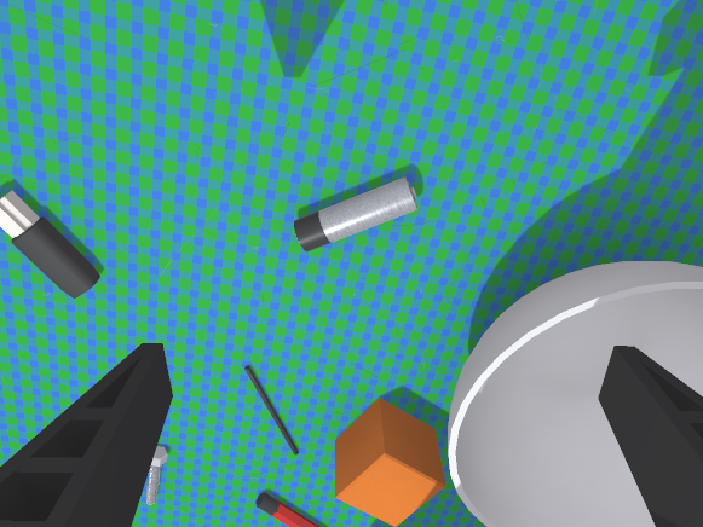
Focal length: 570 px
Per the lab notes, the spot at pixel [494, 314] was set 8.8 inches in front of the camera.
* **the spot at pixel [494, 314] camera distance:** 8.8 inches
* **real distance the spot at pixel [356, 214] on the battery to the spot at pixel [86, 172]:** 3.6 inches
